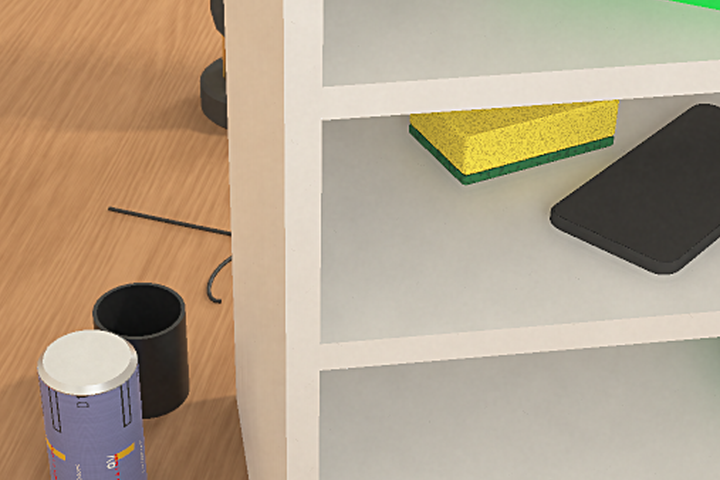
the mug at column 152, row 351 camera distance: 111.7 centimeters
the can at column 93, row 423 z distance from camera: 100.9 centimeters
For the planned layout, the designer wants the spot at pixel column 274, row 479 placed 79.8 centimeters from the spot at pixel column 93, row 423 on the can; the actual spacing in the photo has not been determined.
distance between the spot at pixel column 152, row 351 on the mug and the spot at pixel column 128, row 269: 20.1 centimeters
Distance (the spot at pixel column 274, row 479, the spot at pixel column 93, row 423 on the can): 18.3 centimeters
